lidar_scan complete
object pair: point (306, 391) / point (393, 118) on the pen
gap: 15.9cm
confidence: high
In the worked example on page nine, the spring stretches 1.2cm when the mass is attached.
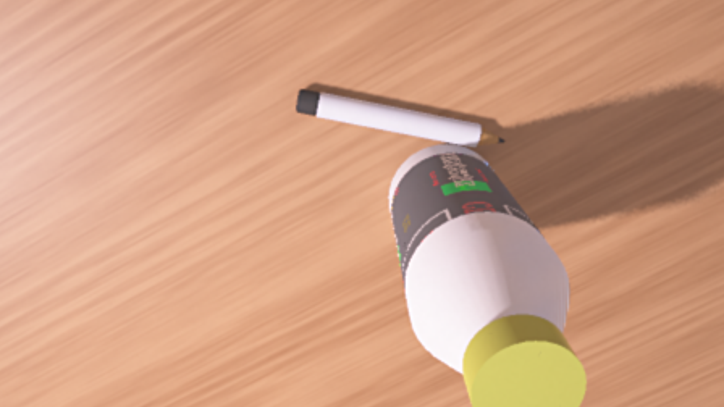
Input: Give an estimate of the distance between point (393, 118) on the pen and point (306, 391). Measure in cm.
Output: 15.9
